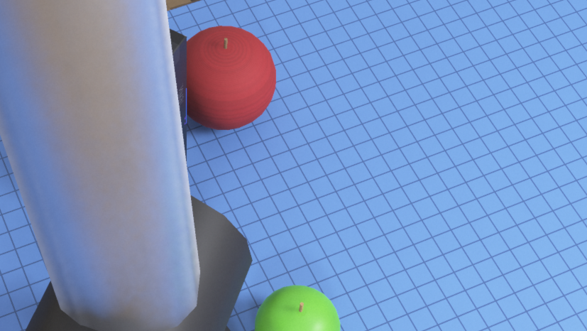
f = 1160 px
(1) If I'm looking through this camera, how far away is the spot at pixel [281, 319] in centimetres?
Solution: 78.6 centimetres
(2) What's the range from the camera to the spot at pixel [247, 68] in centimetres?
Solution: 87.8 centimetres
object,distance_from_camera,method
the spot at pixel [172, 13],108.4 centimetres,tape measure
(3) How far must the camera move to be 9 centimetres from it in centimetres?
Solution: 99.4 centimetres
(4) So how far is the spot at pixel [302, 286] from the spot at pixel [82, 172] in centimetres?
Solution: 36.7 centimetres
